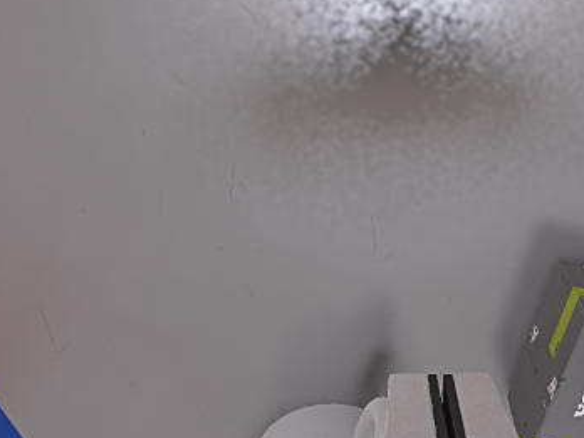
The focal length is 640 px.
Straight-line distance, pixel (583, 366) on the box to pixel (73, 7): 221 millimetres.
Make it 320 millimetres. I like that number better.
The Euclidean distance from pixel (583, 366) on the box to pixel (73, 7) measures 221 millimetres.
